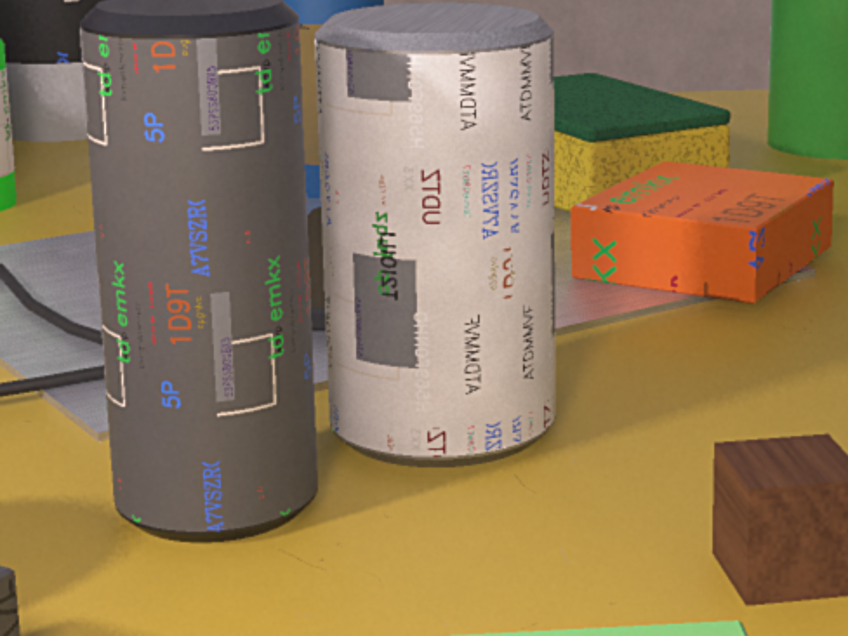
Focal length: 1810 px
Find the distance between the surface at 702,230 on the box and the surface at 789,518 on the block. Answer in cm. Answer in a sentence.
A string stretched from the surface at 702,230 on the box to the surface at 789,518 on the block would measure 23.4 centimetres.
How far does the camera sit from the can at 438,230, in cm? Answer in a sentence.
Relative to the camera, the can at 438,230 sits at a depth of 48.3 centimetres.
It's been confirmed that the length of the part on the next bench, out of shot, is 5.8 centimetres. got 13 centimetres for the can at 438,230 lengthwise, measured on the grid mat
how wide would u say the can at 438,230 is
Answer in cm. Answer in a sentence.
For the can at 438,230, the width is 6.4 centimetres.
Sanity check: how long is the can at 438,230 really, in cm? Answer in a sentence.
The overall length of the can at 438,230 works out to 13 centimetres.
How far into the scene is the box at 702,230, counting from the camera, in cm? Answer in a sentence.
The distance from the camera to the box at 702,230 is 64.3 centimetres.
